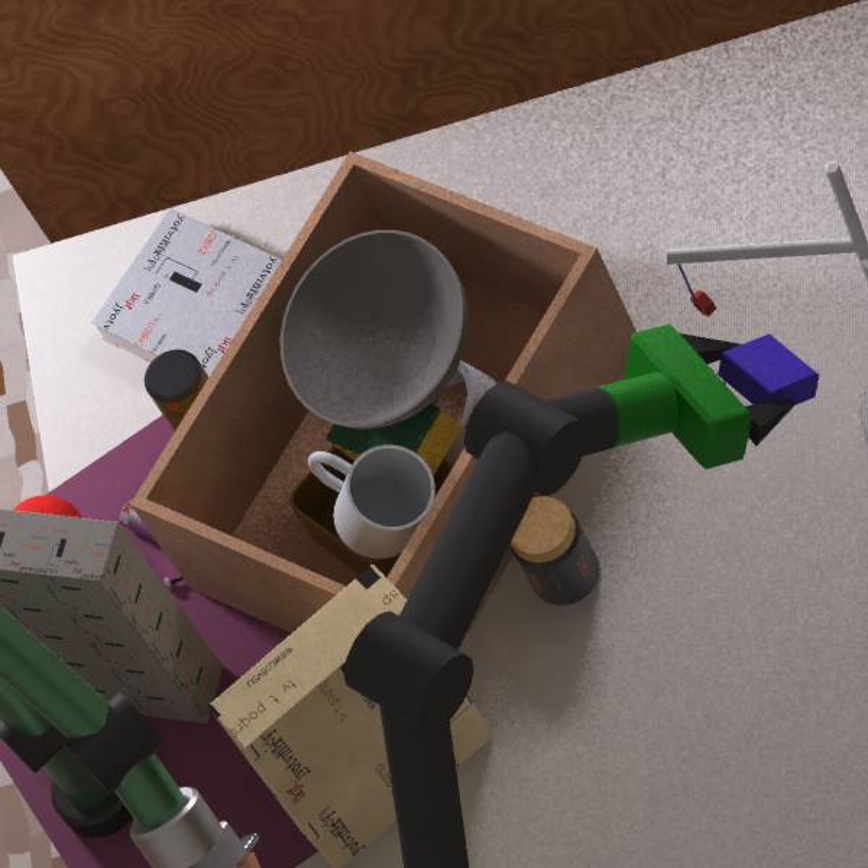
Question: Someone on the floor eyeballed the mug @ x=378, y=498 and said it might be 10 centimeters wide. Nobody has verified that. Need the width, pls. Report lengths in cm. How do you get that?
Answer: Distance ≈ 399.9 cm
Edge pixels: (334, 506), (433, 497)
Size in the image = √((433 − 334)² + (506 − 497)²) = 99 px
Focal length ≈ 4680 px
Real size = distance × size in the image ÷ focal length = 399.9 × 99 ÷ 4680 = 8.5 cm
